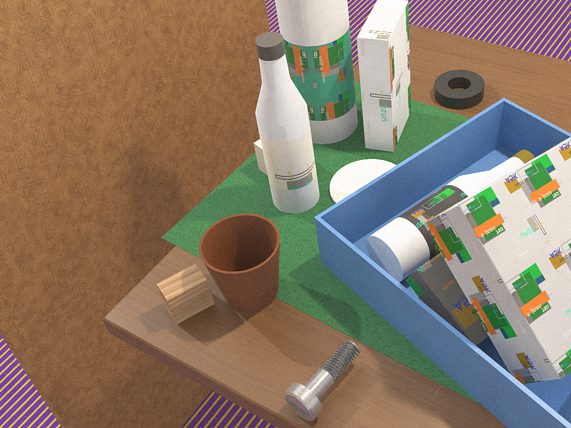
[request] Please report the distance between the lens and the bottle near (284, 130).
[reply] The bottle near (284, 130) sits about 85.8 cm away.
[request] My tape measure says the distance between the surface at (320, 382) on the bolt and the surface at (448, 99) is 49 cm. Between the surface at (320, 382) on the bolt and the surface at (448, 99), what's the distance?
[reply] 49 cm
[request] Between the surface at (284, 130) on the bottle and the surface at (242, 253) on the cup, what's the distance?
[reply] I get 14.9 cm.
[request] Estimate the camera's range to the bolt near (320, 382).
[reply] The camera is 74.4 cm from the bolt near (320, 382).
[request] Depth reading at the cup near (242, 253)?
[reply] The depth is 87.9 cm.
